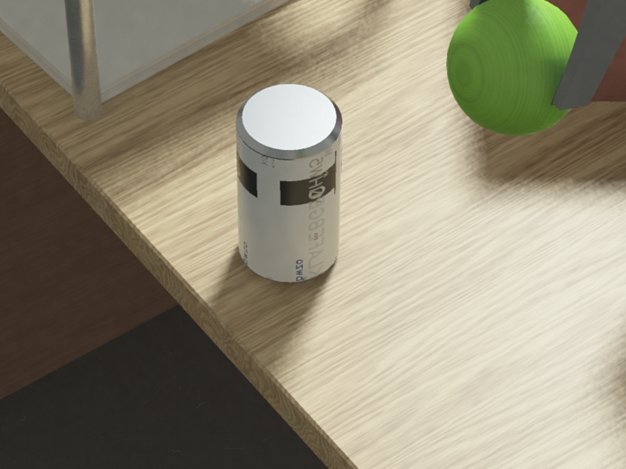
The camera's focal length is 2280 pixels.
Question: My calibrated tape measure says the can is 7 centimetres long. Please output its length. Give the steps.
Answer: Physical span = 7.0 cm, as given
There's nothing to calculate: the length is 7.0 cm.
